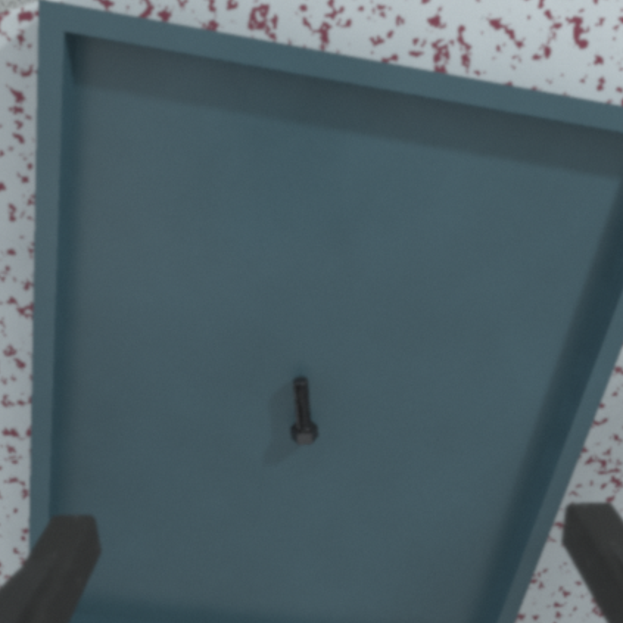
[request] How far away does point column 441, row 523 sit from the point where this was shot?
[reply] ~24.9 cm.
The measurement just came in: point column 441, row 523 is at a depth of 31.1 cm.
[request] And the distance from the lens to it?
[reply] 31.1 cm.
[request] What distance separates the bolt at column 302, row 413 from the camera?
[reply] ~27.3 cm.
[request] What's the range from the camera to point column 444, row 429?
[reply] ~29 cm.
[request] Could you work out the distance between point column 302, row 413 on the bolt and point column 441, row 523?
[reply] ~10.4 cm.
